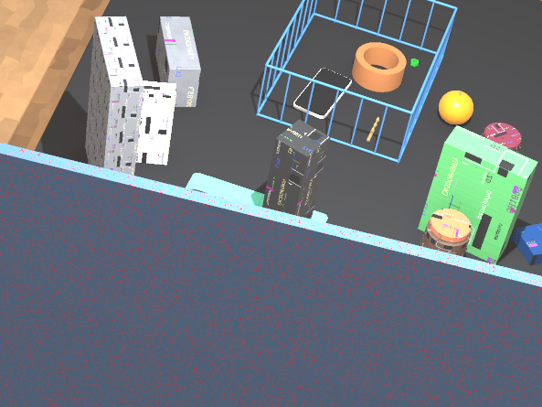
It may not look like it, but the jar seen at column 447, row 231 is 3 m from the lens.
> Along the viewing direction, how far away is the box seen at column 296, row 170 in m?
2.96
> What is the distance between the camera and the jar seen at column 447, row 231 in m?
3
